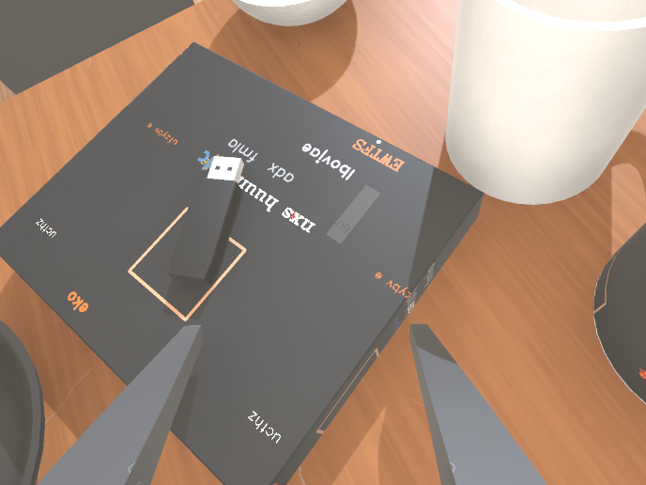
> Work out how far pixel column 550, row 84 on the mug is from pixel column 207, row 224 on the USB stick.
Approx. 123 millimeters.
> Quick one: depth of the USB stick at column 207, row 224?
Approx. 176 millimeters.
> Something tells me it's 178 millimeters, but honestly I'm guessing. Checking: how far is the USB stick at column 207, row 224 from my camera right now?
Approx. 176 millimeters.
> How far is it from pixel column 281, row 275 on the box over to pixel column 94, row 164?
Approx. 107 millimeters.
